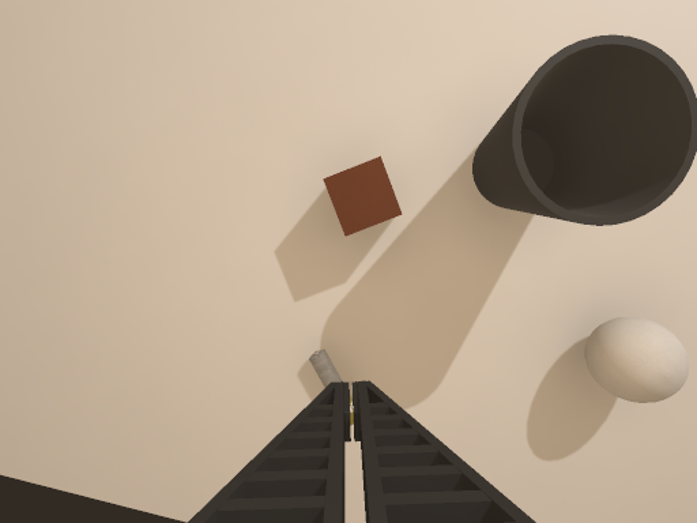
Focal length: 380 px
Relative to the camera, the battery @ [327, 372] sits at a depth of 21 cm.
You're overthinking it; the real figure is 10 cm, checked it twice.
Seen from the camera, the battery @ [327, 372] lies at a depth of 10 cm.
